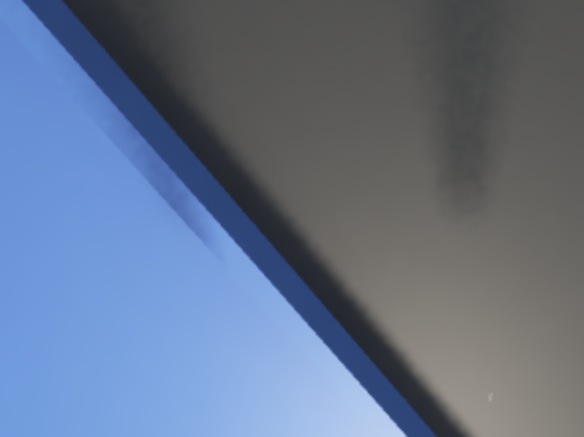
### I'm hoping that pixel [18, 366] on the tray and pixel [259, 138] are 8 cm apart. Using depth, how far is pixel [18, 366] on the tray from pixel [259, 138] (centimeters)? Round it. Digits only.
10

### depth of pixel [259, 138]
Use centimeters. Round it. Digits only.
18

